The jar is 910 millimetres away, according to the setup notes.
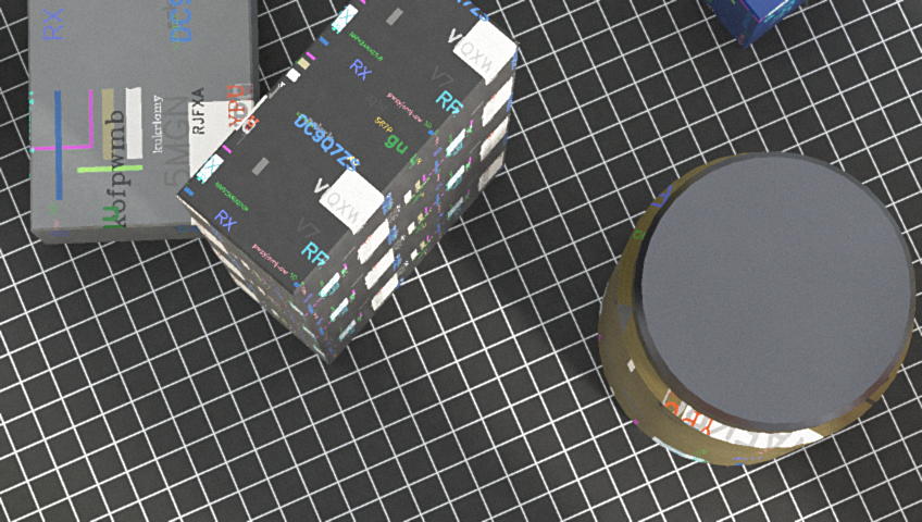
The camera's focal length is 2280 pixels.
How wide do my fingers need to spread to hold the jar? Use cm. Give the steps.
Distance from the camera ≈ 91.0 cm, as given
Endpoints: (626, 245), (893, 378)
Apparent size = sqrt((893 - 626)^2 + (378 - 245)^2) = 298 px
Physical size = distance from the camera * apparent size / focal length = 91.0 * 298 / 2280 = 11.9 cm
